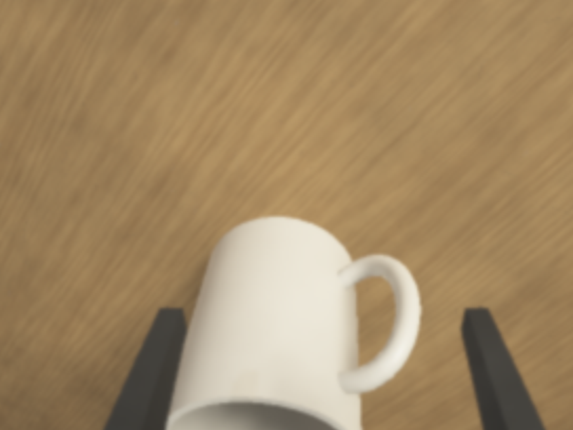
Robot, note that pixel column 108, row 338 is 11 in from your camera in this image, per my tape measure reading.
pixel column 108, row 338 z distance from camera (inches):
11
